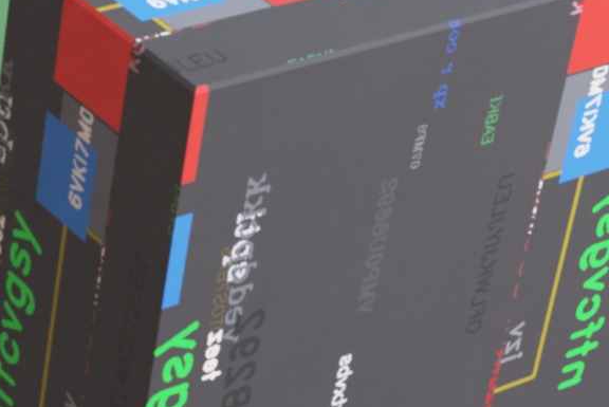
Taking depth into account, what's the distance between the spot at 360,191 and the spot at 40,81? Approximately 6cm.
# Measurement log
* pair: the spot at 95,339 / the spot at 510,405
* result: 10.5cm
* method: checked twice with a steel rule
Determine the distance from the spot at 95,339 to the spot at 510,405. 10.5cm.
